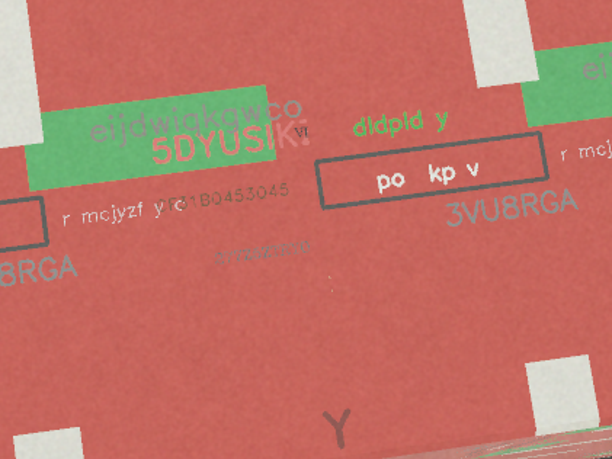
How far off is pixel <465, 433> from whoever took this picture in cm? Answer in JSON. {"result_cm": 18.7}
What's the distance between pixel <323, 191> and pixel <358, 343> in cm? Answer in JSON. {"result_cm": 1.6}
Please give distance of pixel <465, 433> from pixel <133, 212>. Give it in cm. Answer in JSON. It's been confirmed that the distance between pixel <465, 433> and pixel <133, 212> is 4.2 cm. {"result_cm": 4.2}
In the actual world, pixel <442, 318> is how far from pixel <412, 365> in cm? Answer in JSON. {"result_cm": 0.6}
